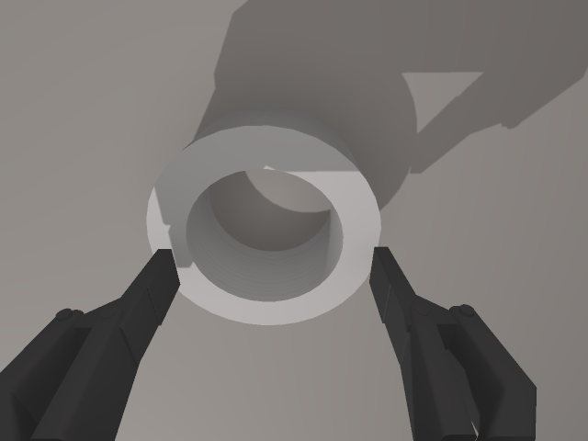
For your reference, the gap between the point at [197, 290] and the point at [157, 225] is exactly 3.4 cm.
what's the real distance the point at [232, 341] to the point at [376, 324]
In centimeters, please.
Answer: 9.5 cm
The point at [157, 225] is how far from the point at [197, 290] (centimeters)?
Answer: 3.4 cm
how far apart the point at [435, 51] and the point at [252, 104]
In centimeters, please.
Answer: 7.7 cm
